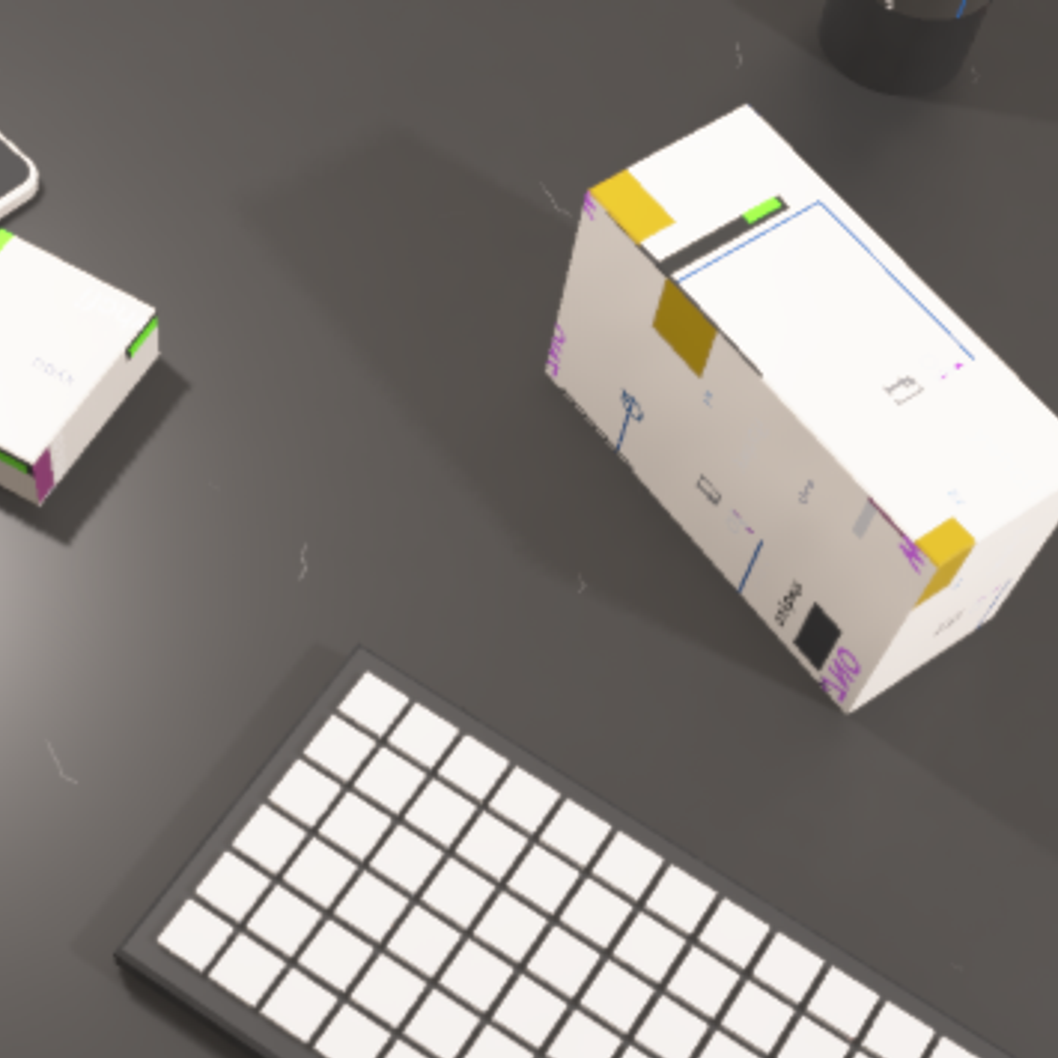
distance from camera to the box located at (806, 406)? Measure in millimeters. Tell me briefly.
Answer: About 599 millimeters from the camera.
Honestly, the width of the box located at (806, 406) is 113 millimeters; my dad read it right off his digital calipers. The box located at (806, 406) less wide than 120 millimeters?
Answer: Yes
